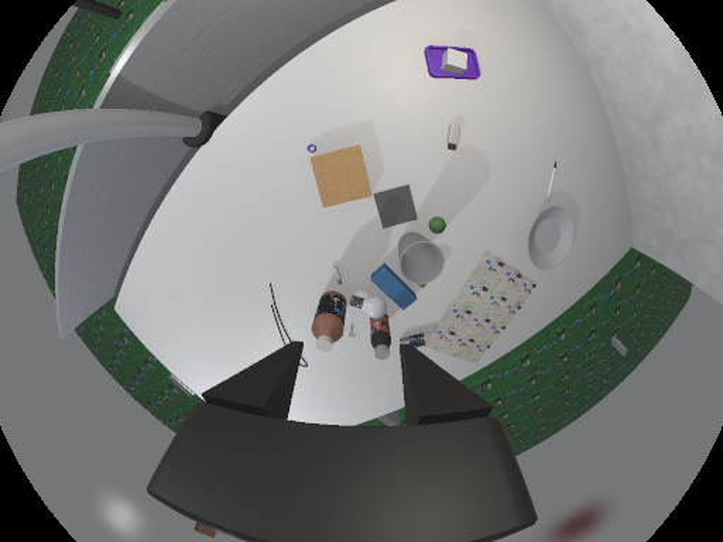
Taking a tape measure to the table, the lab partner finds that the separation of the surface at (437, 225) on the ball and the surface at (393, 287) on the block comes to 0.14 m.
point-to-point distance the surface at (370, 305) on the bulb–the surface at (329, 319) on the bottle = 0.091 m
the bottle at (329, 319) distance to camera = 0.401 m
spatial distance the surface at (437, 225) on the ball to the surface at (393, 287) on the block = 0.14 m
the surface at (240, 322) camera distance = 0.527 m
